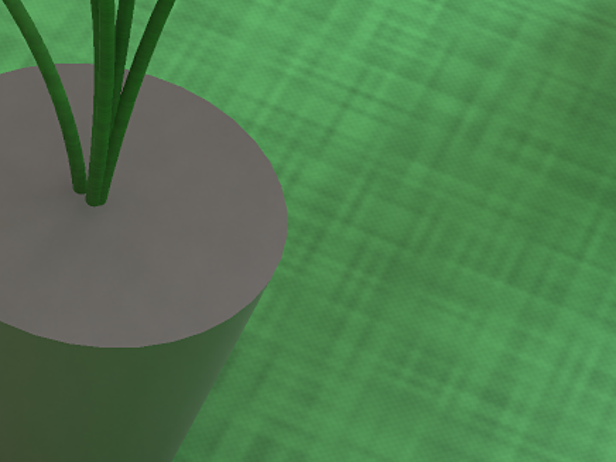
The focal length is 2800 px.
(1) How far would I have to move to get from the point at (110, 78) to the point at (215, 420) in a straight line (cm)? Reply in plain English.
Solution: A straight line from the point at (110, 78) to the point at (215, 420) would be 15.1 cm long.
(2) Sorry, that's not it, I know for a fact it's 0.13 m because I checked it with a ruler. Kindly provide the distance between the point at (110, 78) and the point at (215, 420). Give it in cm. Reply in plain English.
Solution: Measured point to point, the point at (110, 78) and the point at (215, 420) are 13 cm apart.
